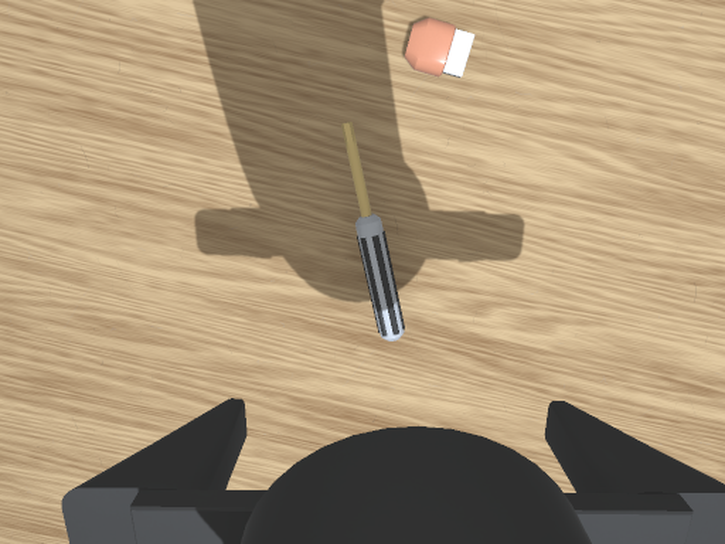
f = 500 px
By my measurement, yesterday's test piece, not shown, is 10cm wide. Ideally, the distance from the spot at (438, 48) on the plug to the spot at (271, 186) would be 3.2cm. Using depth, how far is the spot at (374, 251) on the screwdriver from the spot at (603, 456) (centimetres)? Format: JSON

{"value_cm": 16}

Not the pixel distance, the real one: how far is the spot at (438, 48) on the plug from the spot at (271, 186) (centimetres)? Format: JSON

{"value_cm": 10.8}

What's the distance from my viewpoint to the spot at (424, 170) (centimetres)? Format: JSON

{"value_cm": 26.5}

